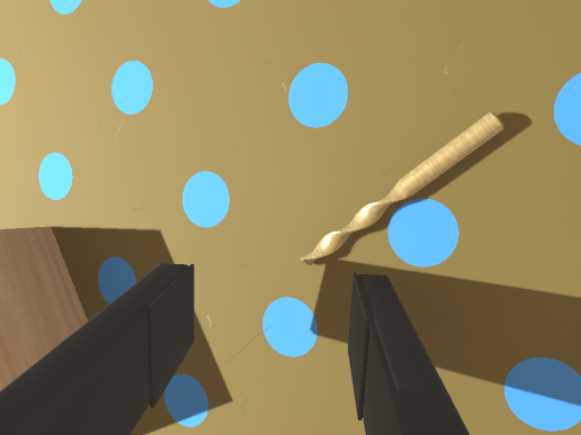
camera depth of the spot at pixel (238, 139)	14.2 cm
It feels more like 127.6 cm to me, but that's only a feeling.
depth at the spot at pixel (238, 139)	14.2 cm
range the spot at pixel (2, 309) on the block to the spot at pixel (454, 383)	14.8 cm
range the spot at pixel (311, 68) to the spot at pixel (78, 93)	9.7 cm
